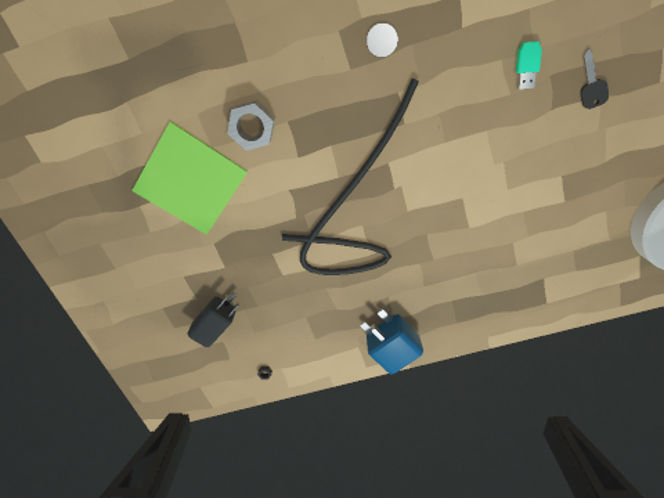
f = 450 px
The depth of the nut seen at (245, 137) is 35.4 cm.
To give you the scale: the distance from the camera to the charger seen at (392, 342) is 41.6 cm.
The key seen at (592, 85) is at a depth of 34.2 cm.
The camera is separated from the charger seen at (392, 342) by 41.6 cm.
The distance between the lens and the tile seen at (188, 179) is 37.8 cm.
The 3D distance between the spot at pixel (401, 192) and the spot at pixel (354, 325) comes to 14.6 cm.
